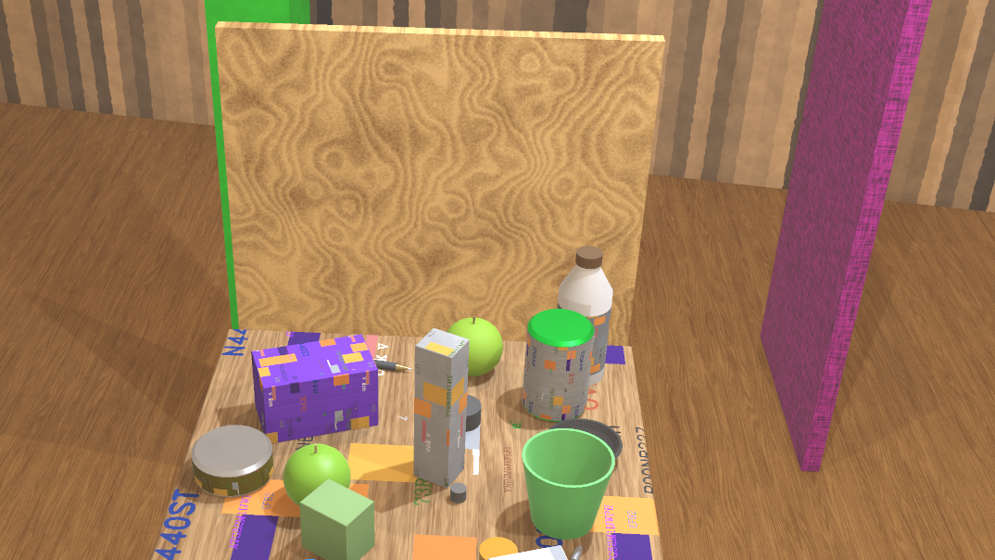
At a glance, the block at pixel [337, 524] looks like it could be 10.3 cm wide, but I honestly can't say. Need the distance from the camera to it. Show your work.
Actual span ~ 8.3 cm
Endpoints: (300, 506), (373, 542)
Span in the image = sqrt((373 - 300)**2 + (542 - 506)**2) = 81 px
Focal length ~ 1240 px
Depth = focal length * actual span / span in the image = 1240 * 8.3 / 81 = 127.1 cm
